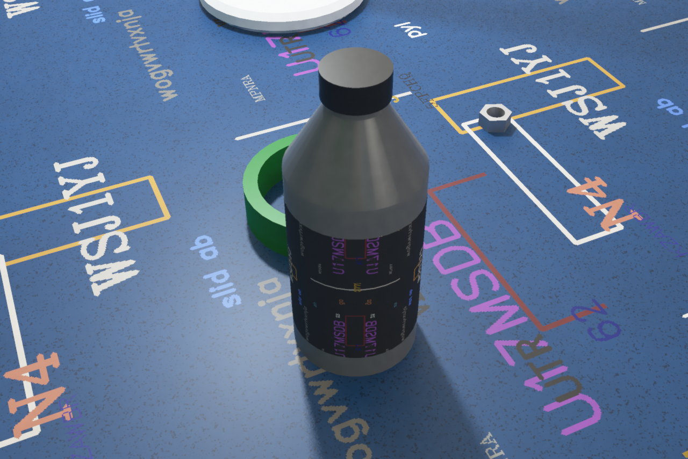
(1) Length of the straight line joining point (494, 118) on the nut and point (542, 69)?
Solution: 91 mm
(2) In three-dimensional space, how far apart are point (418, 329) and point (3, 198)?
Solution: 274 mm
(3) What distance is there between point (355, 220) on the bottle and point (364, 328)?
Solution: 69 mm
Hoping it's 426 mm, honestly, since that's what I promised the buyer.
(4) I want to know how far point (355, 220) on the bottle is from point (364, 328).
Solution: 69 mm
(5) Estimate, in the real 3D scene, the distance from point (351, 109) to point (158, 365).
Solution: 179 mm
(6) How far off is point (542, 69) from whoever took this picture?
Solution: 619 mm
